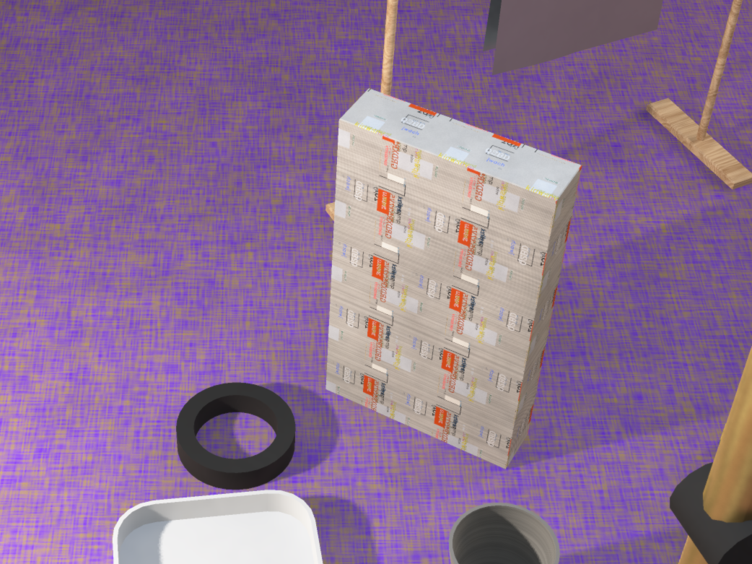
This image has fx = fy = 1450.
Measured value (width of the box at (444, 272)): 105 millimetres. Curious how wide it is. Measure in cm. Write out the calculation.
Actual size ≈ 10.5 cm, as given
Answer: 10.5 cm
